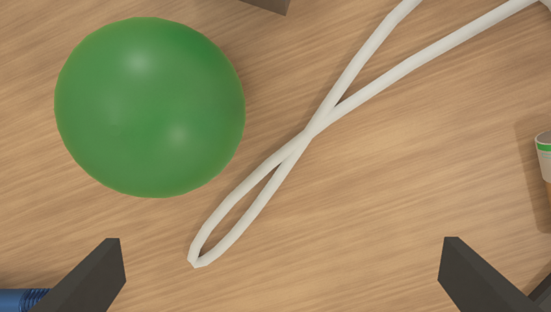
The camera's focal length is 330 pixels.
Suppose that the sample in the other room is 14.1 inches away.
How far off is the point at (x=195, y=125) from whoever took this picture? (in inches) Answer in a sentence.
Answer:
Measured from the camera, the point at (x=195, y=125) is 4.3 inches away.
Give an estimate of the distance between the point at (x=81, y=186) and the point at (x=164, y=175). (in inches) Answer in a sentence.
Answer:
Going straight from the point at (x=81, y=186) to the point at (x=164, y=175) covers 4.2 inches.
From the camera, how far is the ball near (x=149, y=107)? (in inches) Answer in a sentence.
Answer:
Measured from the camera, the ball near (x=149, y=107) is 4.1 inches away.
